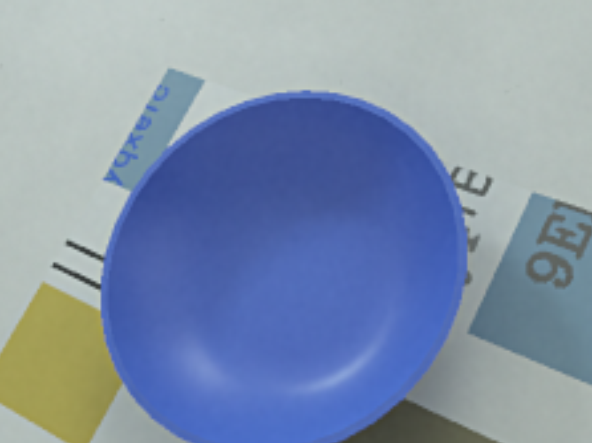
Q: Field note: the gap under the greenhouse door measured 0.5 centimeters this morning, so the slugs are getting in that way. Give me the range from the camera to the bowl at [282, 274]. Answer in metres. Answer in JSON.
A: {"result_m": 0.358}
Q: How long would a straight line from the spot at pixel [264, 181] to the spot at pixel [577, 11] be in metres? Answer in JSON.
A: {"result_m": 0.139}
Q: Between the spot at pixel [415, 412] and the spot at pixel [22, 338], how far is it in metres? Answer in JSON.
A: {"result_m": 0.165}
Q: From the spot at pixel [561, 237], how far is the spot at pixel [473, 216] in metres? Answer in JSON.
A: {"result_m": 0.033}
